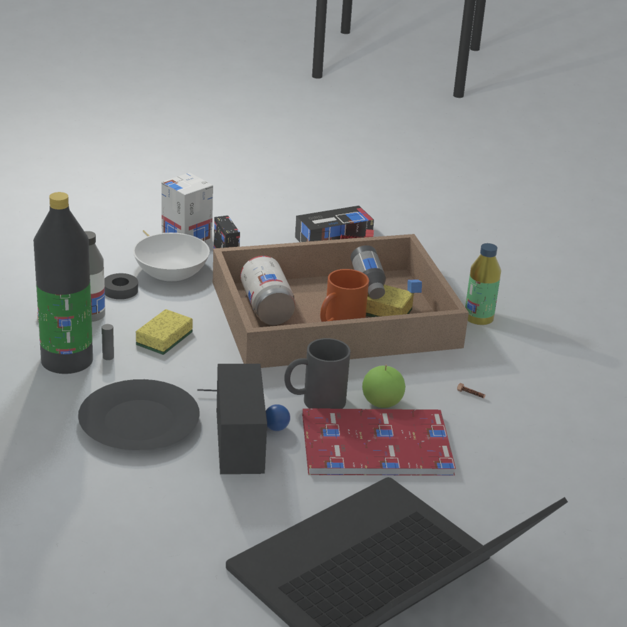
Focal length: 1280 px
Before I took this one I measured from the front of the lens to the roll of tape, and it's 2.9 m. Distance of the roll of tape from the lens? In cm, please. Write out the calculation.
Depth: about 290.0 cm (as stated)
There's nothing to calculate: the depth is 290.0 cm.
